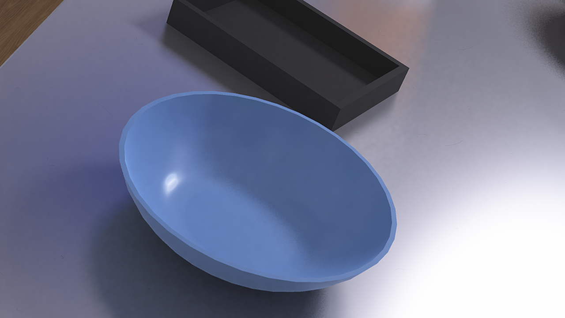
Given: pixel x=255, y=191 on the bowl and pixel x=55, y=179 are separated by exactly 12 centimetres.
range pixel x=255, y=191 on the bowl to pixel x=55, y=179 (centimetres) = 12
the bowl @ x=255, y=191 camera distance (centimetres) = 63
